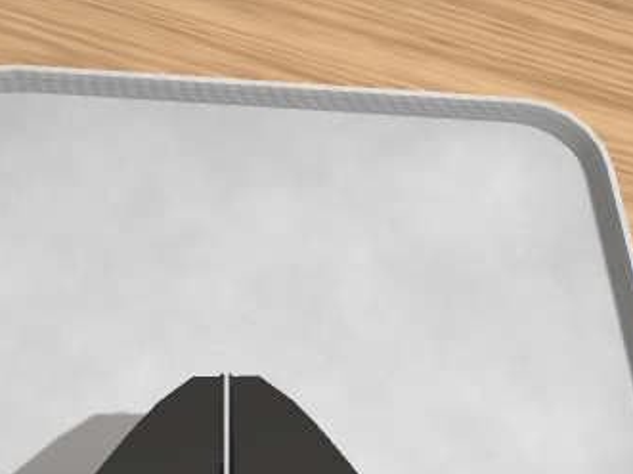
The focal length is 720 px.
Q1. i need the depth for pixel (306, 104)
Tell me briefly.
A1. 27.5 centimetres, roughly.

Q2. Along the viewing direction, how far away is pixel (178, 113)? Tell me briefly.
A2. Around 26.6 centimetres.

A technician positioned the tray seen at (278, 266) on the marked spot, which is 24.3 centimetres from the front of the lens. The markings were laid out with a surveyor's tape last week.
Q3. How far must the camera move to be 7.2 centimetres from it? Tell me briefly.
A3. It works out to 17.1 centimetres.

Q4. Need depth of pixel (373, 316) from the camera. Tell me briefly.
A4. 24 centimetres.

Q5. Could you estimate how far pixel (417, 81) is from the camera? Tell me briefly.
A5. The camera is 29.9 centimetres from pixel (417, 81).

